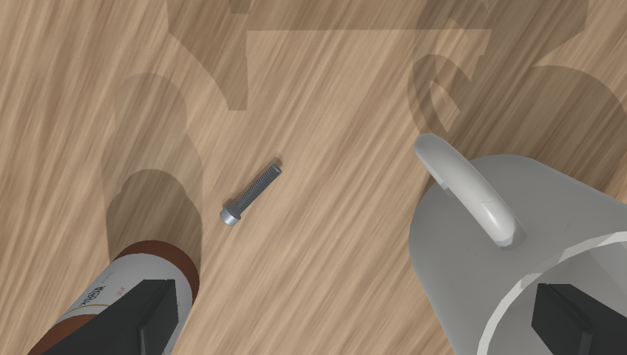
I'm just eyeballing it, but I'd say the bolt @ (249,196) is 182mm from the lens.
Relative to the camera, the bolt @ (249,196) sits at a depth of 205mm.
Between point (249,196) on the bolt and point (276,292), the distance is 57mm.
